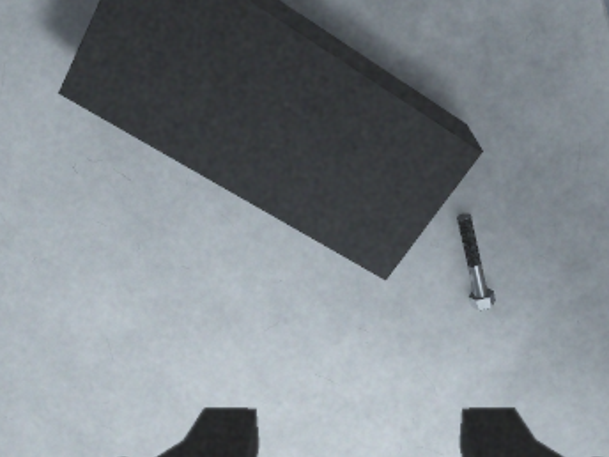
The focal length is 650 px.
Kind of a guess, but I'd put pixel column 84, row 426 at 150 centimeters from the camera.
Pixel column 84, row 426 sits 42.8 centimeters from the camera.
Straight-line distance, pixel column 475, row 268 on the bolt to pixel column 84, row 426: 26.7 centimeters.
